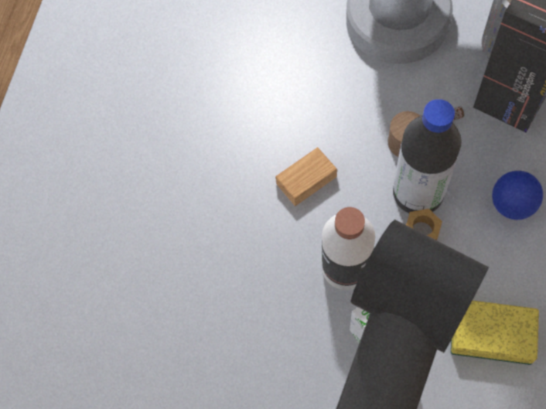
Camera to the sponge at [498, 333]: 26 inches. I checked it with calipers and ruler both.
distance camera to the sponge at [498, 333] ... 26 inches.
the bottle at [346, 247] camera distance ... 24.8 inches.
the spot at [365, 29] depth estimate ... 30.9 inches.
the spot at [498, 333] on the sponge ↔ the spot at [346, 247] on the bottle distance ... 6.1 inches.
